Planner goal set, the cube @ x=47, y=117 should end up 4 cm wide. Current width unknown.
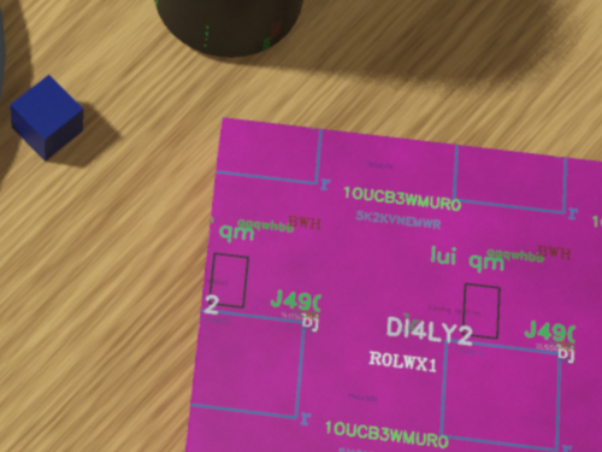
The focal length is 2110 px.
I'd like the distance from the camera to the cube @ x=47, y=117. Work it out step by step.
Physical size ≈ 3.3 cm
Edge pixels: (24, 94), (70, 140)
Size in the image = sqrt((70 - 24)^2 + (140 - 94)^2) = 65 px
Depth = focal length * physical size / size in the image = 2110 * 3.3 / 65 = 107.1 cm
